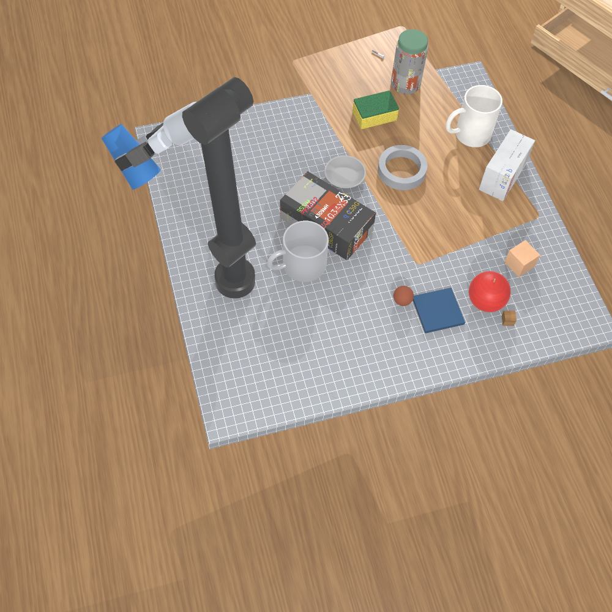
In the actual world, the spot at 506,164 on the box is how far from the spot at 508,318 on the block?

A string stretched from the spot at 506,164 on the box to the spot at 508,318 on the block would measure 0.33 m.

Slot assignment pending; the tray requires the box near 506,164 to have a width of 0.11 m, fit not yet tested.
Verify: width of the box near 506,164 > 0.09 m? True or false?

false

